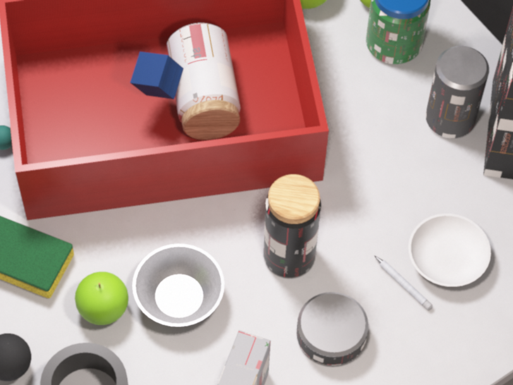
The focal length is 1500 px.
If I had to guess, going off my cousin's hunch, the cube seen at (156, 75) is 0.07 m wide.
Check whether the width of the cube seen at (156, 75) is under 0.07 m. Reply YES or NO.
YES
